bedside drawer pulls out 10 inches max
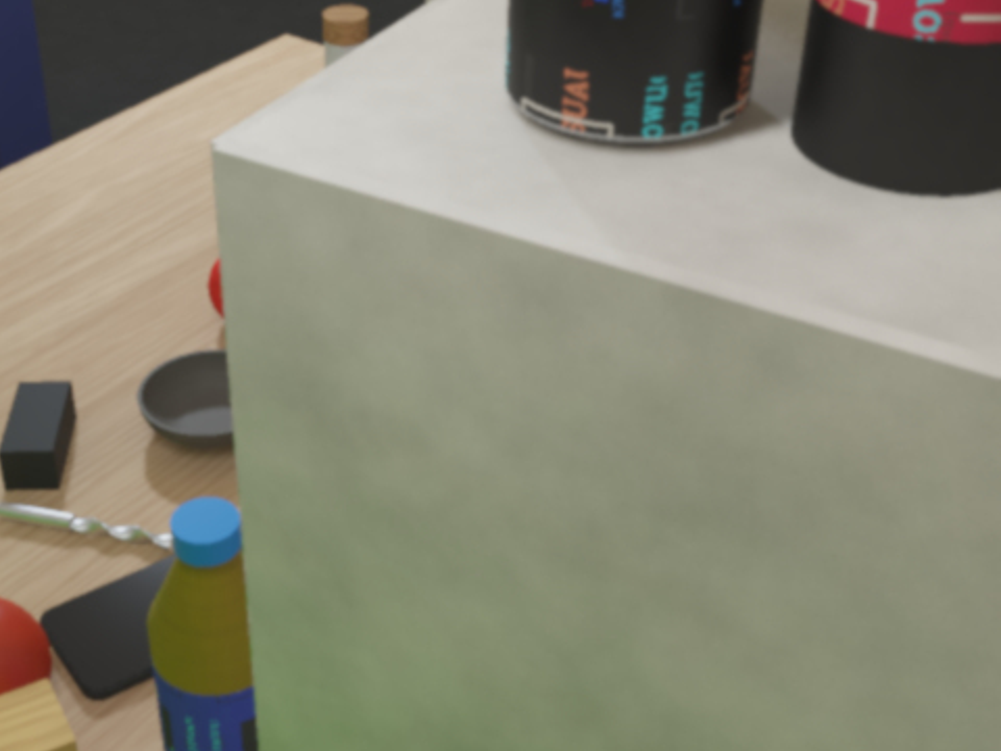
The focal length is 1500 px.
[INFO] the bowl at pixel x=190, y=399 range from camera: 40 inches.
